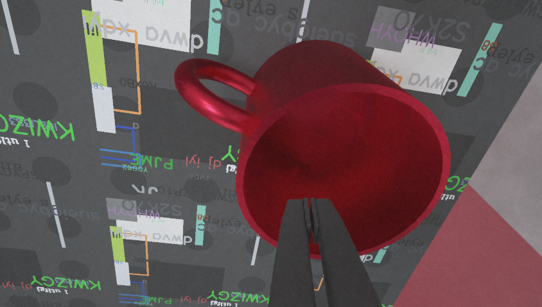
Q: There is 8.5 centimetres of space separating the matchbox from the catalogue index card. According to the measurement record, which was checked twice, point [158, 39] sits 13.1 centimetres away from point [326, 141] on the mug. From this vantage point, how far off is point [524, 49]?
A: about 19.3 centimetres
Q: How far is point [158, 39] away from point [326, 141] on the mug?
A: 13.1 centimetres
